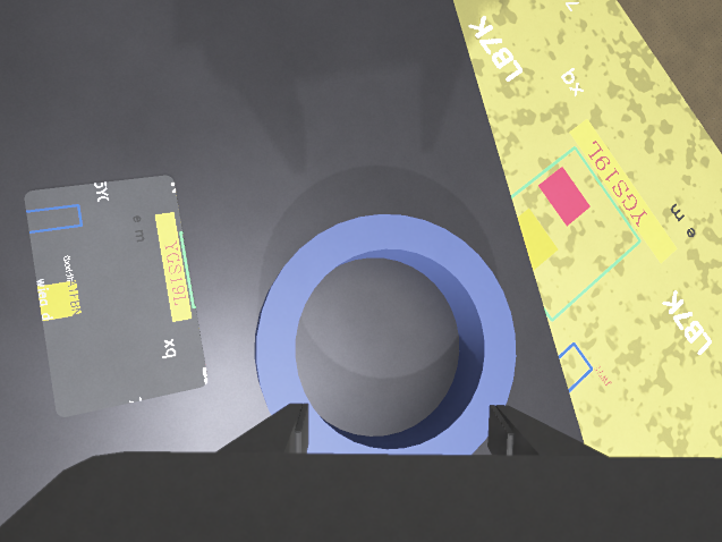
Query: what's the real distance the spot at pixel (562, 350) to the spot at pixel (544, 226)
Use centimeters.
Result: 6 cm
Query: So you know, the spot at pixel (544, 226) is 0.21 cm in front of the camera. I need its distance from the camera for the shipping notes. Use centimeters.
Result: About 24.3 cm, going by the photo. Is 0.21 cm a typo?
